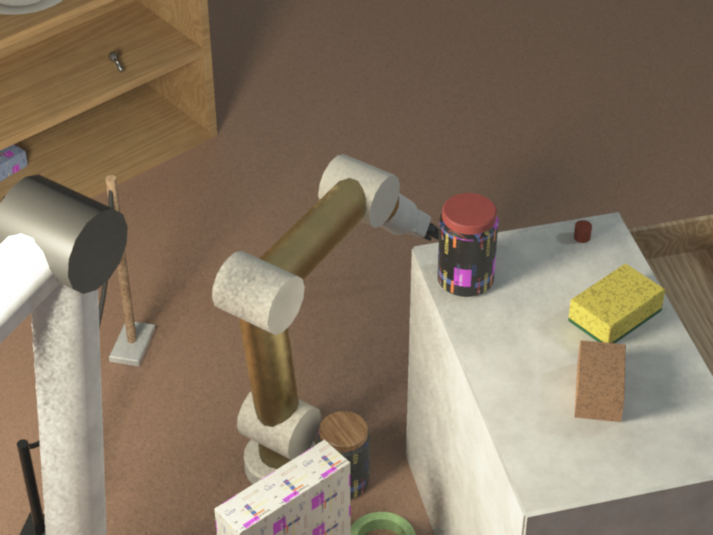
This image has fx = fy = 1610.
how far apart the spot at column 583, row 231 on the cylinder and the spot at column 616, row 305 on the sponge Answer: Approx. 0.18 metres
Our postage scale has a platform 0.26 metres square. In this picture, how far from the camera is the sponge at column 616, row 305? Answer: Approx. 2.17 metres
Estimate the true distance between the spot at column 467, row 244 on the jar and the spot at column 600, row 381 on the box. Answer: Approx. 0.26 metres
